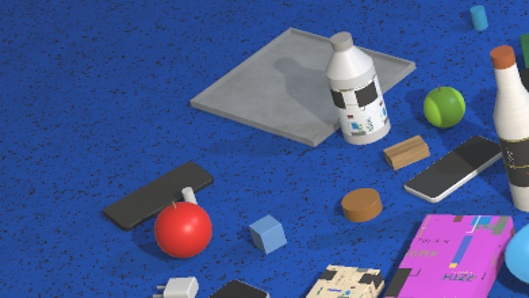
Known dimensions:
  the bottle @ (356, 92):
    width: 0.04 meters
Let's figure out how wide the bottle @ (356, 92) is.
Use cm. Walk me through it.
True size = 4.0 cm, as given
Answer: 4.0 cm
